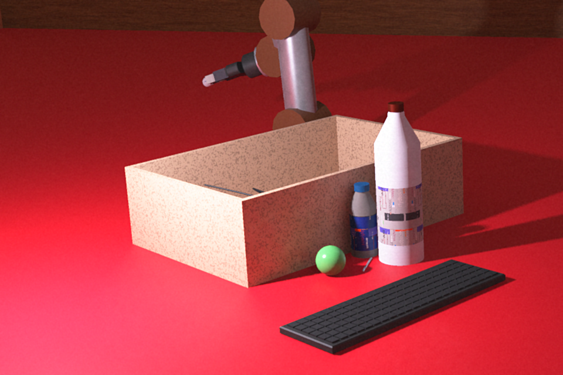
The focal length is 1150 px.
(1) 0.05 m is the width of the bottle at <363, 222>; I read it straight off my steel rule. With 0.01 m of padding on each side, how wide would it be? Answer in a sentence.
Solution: It works out to 0.07 m.
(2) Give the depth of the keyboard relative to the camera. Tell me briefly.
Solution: Depth: 1.87 m.
